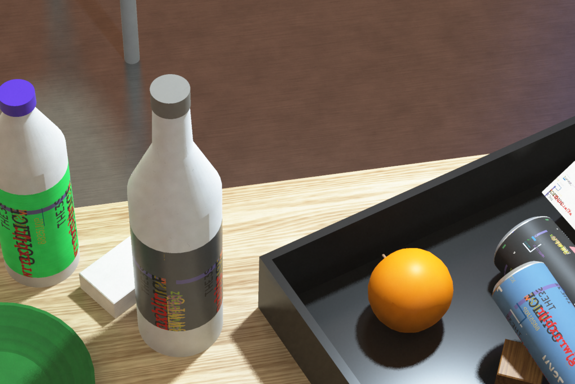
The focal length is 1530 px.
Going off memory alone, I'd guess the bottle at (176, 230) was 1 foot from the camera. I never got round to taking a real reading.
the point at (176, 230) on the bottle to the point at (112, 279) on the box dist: 0.6 feet.
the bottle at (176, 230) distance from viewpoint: 4 feet.
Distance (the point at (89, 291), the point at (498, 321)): 1.2 feet.
